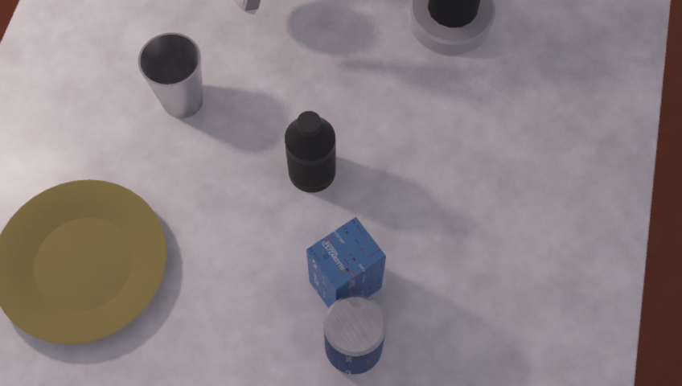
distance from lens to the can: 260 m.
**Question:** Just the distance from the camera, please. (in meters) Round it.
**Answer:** I think there's been a mix-up: it looks like 1.03 m, not 260 m.

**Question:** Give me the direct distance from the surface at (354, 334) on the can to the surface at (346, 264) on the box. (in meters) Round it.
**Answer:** Approx. 0.08 m

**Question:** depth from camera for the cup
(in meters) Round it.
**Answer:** Approx. 1.26 m

